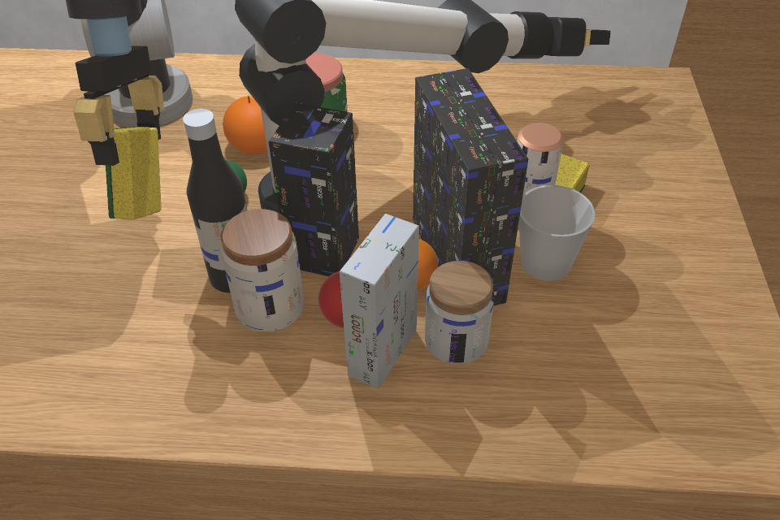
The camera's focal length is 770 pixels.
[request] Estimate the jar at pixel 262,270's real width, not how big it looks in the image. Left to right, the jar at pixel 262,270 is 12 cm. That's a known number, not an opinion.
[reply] 12 cm.
